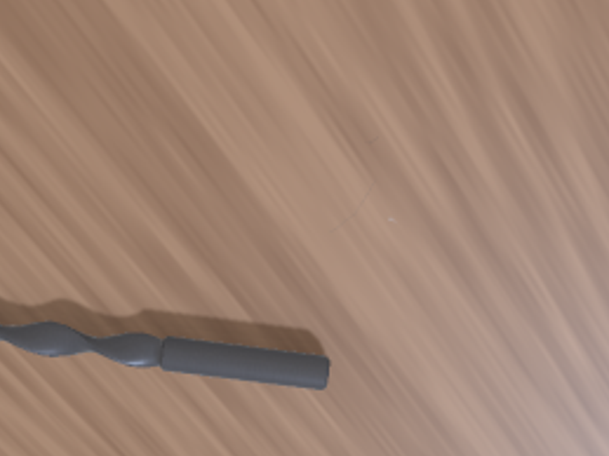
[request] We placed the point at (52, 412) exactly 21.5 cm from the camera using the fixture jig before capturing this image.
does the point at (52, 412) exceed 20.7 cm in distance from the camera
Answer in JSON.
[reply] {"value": true}
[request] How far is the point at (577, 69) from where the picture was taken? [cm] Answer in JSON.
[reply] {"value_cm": 18.1}
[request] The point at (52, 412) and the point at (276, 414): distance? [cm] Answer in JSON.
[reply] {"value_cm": 5.9}
